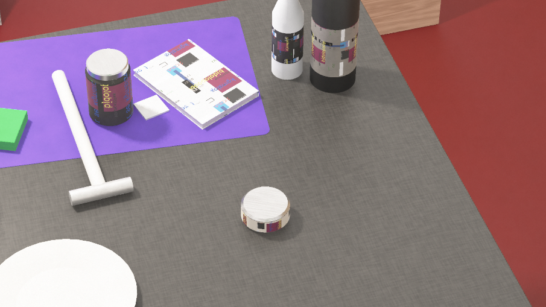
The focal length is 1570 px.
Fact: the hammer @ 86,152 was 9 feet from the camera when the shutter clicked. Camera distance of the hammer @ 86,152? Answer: 9 feet from the camera.
